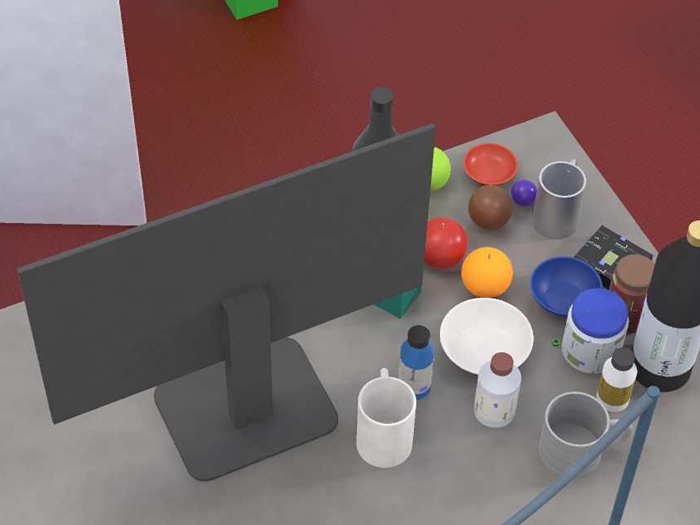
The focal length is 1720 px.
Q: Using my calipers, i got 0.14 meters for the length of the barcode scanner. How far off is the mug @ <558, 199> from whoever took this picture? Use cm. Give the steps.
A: Physical size: about 11.5 cm
Edge pixels: (552, 239), (565, 162)
Size in the image = sqrt((565 - 552)^2 + (239 - 162)^2) = 78 px
Depth = focal length * physical size / size in the image = 1720 * 11.5 / 78 = 253.6 cm
